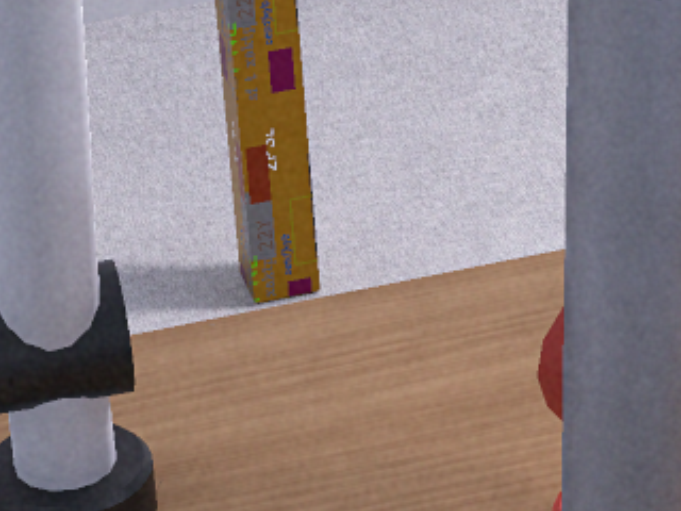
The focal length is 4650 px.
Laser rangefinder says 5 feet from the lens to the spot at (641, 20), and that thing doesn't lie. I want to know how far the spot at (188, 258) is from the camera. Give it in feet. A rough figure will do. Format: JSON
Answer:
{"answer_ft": 12}
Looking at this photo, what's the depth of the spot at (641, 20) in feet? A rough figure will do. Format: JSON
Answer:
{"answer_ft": 5}
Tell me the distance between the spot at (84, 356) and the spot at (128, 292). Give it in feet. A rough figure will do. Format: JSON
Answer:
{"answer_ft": 6}
